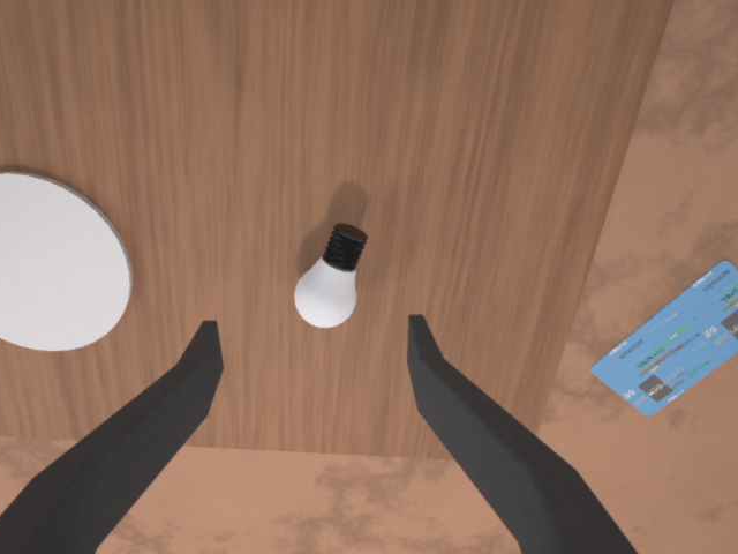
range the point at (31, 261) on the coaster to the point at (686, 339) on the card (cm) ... 34.2
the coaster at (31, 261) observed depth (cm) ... 23.8
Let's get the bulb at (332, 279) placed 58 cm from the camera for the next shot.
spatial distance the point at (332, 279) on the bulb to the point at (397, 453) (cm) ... 13.6
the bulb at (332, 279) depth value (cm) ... 23.2
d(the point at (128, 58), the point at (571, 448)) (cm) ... 31.7
